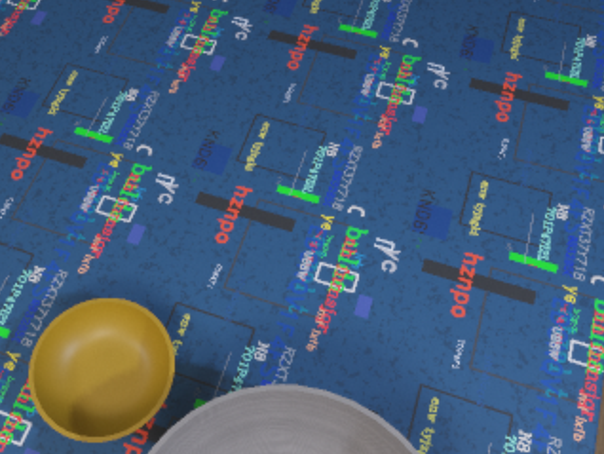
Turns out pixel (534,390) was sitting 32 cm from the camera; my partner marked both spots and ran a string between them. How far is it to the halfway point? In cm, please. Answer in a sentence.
That comes to 16 cm.
